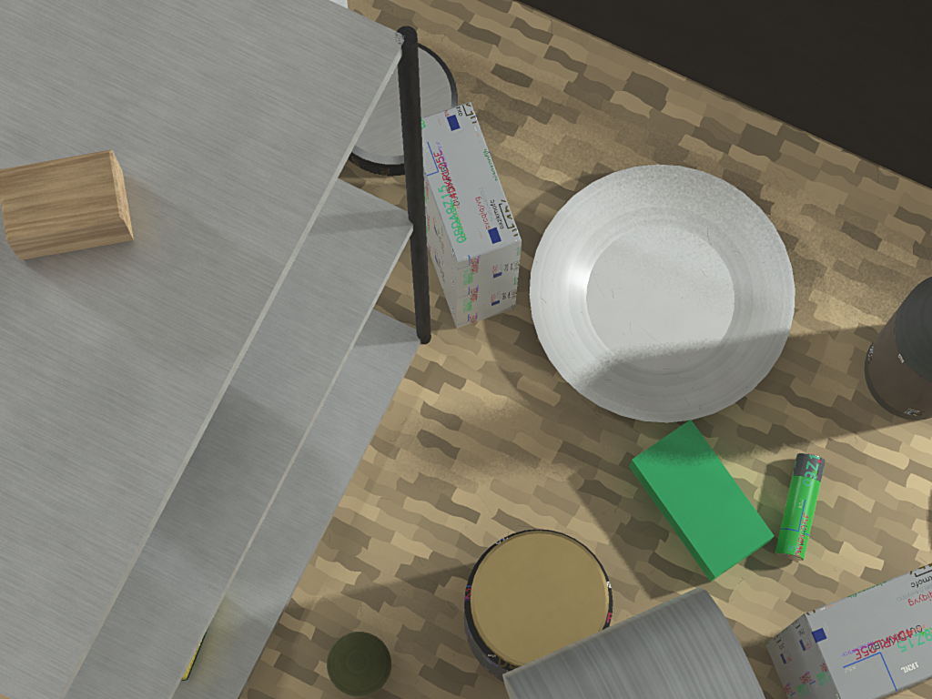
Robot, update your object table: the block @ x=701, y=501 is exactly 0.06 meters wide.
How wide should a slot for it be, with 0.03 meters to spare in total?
0.09 meters

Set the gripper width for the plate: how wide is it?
0.21 meters

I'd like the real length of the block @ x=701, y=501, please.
0.11 meters

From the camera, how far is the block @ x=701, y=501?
1.91 meters

